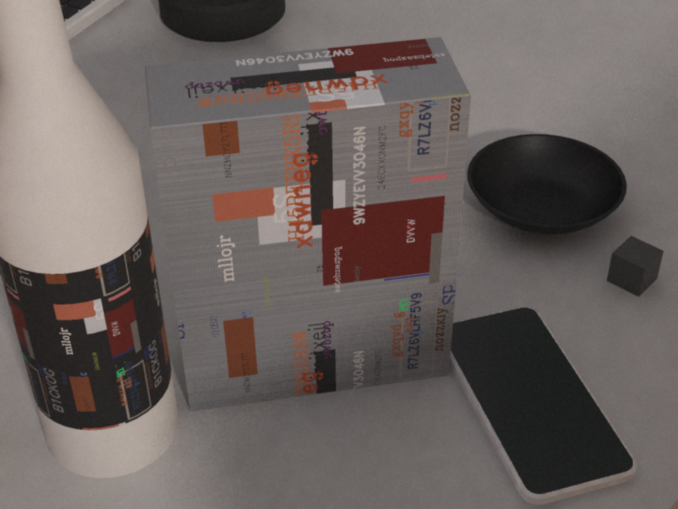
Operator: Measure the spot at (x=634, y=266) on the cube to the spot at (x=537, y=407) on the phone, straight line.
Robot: about 13.2 cm
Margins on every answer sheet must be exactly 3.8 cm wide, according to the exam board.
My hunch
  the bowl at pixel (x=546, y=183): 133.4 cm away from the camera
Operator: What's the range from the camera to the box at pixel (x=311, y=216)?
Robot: about 57.1 cm
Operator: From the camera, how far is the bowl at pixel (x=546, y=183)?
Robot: about 81 cm
